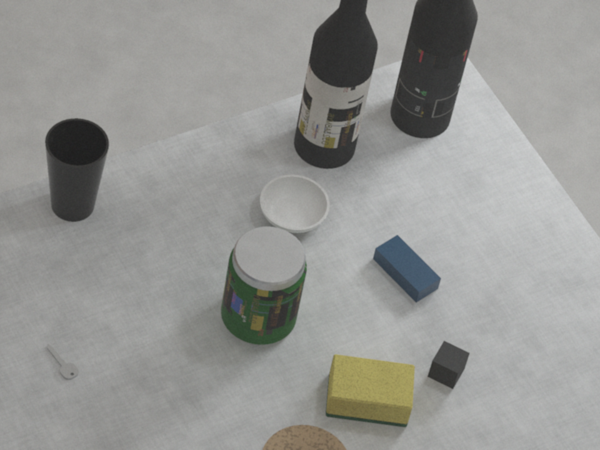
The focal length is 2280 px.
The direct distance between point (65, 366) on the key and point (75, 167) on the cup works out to 0.2 metres.
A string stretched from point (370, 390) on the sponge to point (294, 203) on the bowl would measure 0.3 metres.
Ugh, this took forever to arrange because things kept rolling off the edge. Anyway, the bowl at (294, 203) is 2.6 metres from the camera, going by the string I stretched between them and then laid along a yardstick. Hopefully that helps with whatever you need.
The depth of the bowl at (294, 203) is 2.6 metres.
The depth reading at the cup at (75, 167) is 2.5 metres.
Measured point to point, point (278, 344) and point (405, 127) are 0.3 metres apart.
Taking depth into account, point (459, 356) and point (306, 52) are 1.2 metres apart.
